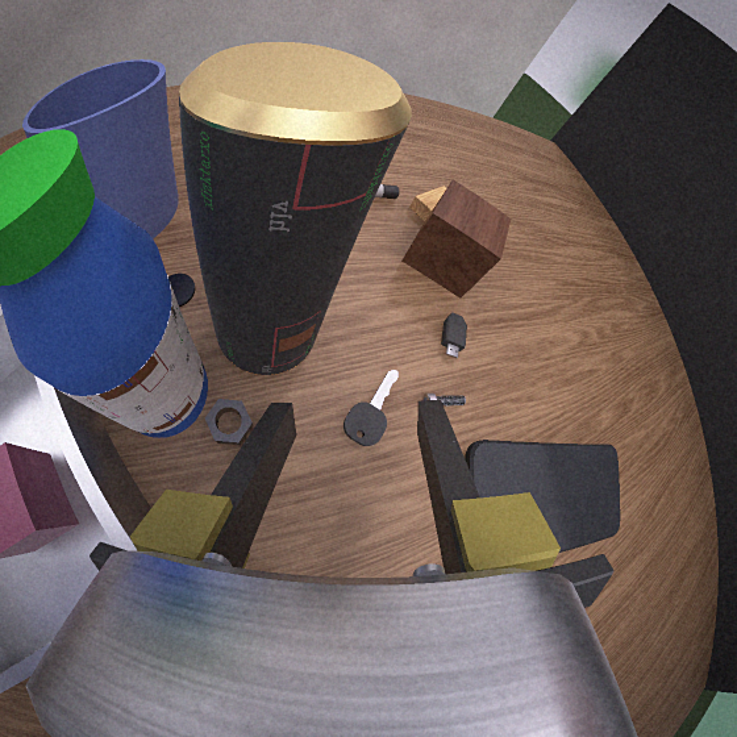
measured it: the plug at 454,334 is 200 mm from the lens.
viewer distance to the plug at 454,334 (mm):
200
